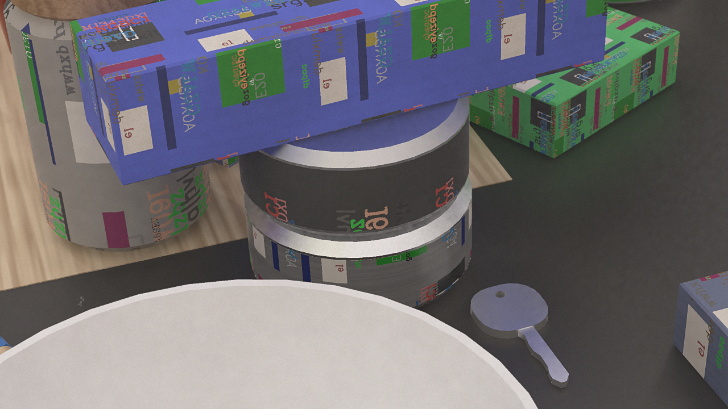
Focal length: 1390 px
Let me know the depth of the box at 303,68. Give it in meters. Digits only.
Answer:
0.461
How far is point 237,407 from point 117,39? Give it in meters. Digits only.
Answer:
0.128
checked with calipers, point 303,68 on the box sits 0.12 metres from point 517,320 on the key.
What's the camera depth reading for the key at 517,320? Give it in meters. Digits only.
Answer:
0.497
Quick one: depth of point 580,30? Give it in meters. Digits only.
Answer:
0.502
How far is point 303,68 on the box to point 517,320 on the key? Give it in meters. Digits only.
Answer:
0.12
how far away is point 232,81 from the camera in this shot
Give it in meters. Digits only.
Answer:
0.453
